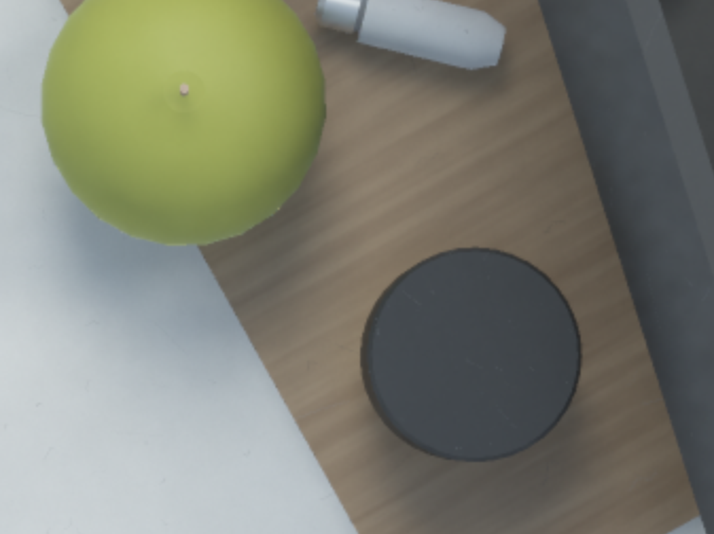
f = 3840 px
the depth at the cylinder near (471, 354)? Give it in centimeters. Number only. 109.2
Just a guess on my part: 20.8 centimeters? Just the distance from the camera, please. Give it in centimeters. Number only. 109.2
